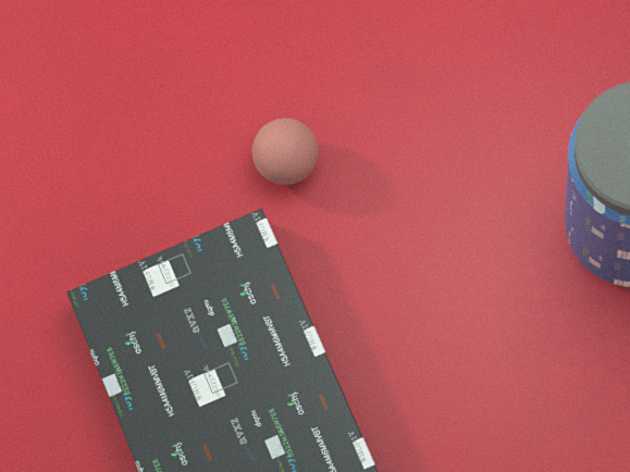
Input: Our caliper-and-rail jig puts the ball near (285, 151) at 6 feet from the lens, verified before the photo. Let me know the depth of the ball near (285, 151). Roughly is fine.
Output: 6 feet.
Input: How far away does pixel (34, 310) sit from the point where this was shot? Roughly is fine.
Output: 6 feet.
